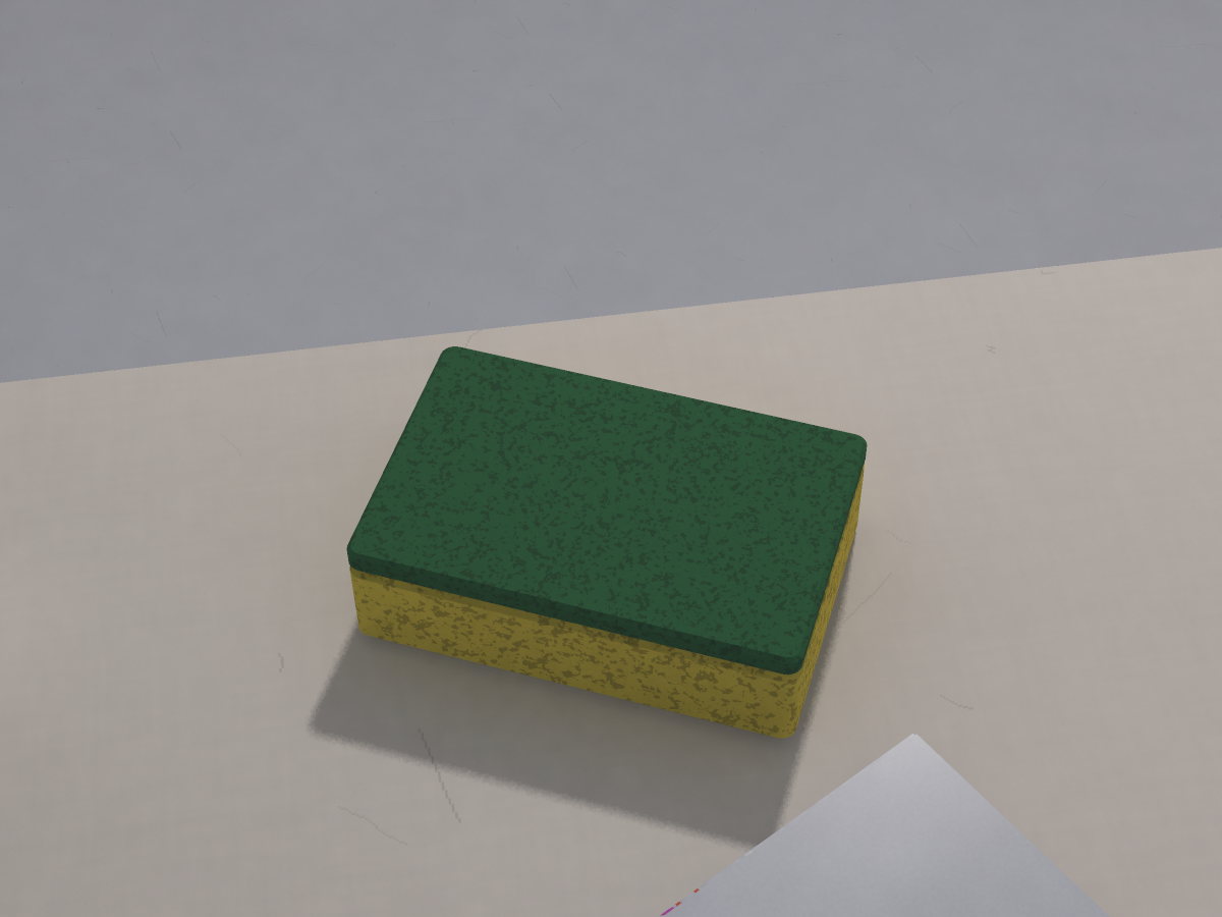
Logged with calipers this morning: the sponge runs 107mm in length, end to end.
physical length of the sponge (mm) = 107
